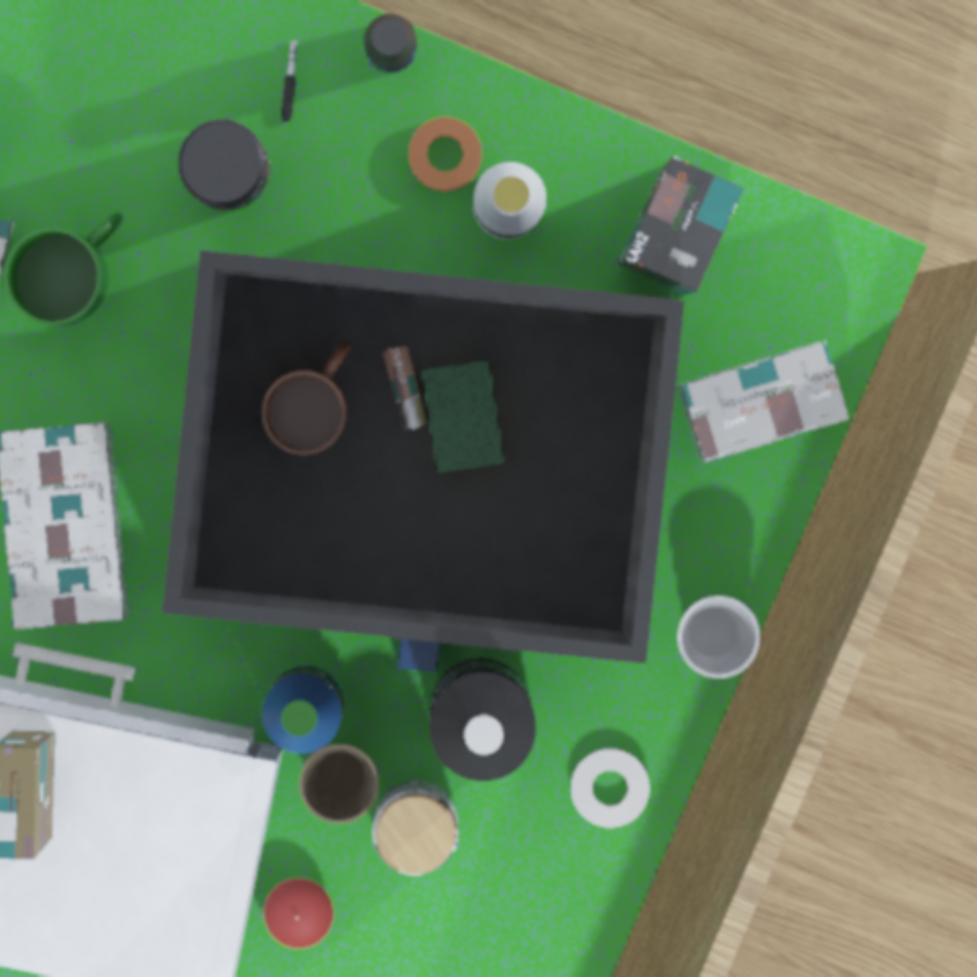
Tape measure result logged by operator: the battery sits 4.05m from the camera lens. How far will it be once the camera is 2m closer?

2.05m

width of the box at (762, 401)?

0.07m

